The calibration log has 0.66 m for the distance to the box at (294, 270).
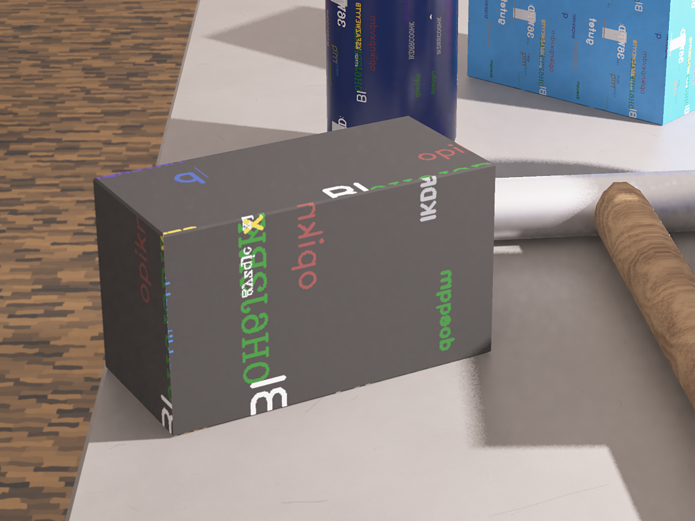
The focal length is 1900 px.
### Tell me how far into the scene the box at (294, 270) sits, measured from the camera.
0.66 m

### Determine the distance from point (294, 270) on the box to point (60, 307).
Approx. 1.683 m

